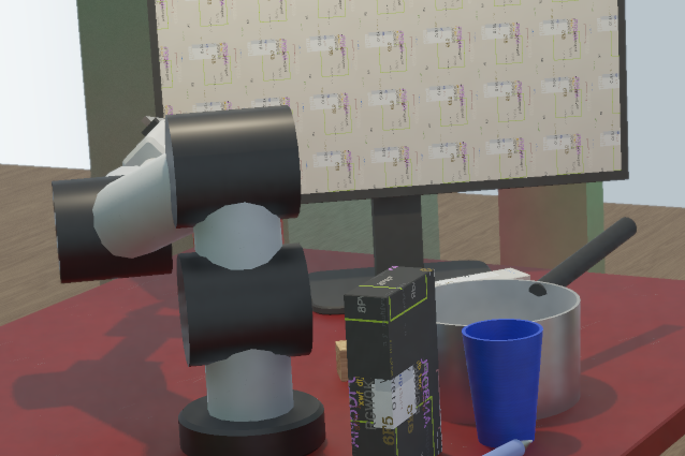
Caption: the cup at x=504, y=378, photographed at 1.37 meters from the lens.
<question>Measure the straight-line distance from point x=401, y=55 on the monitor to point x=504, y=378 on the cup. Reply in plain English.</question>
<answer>0.46 meters</answer>
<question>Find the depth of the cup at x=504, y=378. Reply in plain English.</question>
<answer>1.37 meters, going by the figure you gave.</answer>
